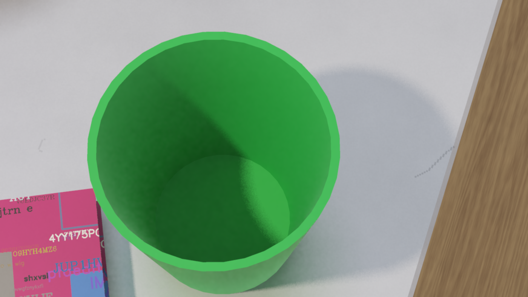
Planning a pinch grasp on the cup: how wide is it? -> Probably around 8.4 cm.
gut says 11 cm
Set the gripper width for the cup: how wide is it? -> 8.4 cm, roughly.
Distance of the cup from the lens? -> I'd estimate 54.2 cm.
